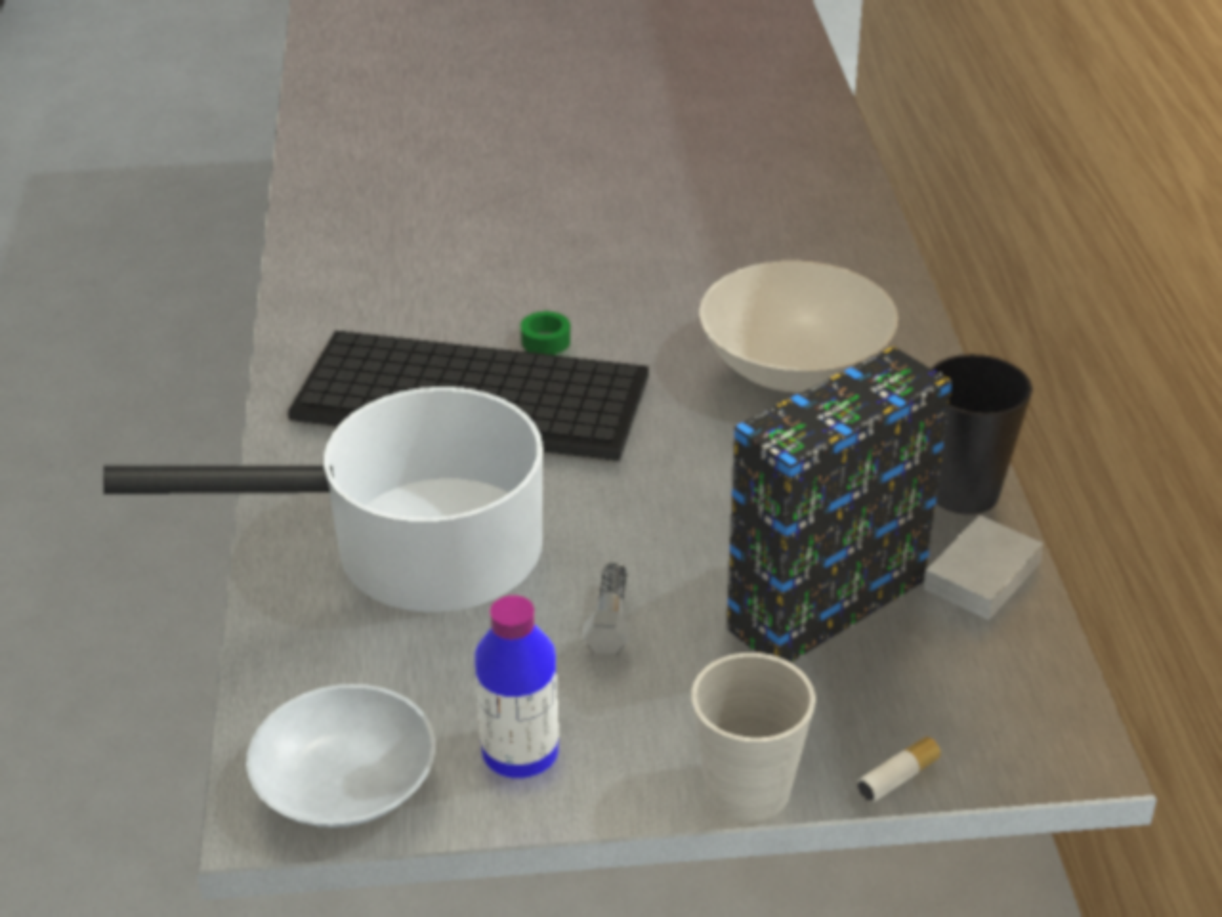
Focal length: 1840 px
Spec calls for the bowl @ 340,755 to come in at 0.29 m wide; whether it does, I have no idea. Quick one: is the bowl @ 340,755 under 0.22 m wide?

yes

